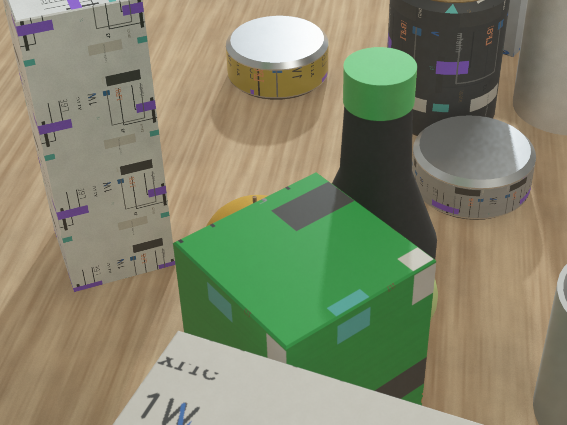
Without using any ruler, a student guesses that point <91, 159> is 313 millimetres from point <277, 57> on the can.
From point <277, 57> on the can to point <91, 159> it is 253 millimetres.
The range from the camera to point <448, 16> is 687 millimetres.
